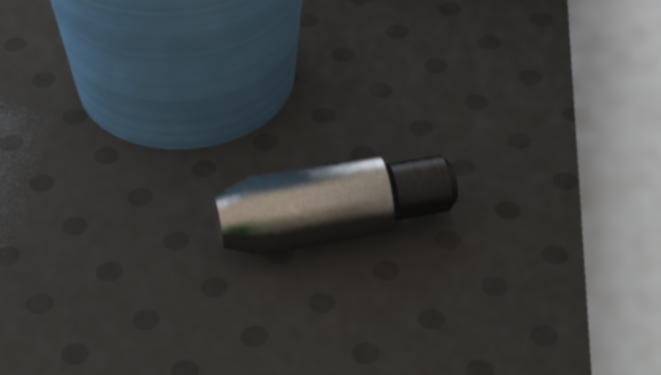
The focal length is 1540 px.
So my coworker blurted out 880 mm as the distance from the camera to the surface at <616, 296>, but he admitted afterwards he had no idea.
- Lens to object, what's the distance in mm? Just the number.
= 251
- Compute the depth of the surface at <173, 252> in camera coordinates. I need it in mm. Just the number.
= 304
